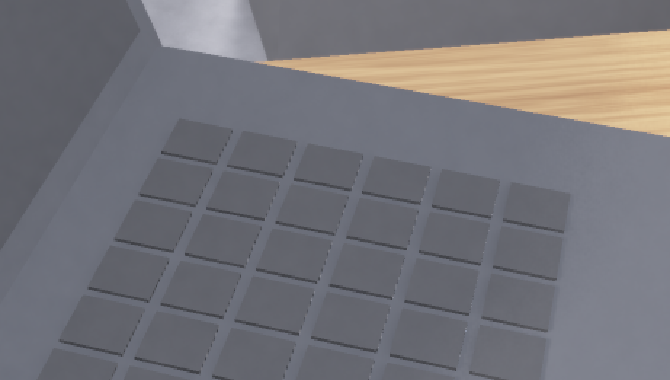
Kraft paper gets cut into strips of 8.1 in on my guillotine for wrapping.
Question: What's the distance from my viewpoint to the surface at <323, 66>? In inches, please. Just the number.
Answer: 17.2

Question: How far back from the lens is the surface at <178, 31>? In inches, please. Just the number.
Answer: 81.3

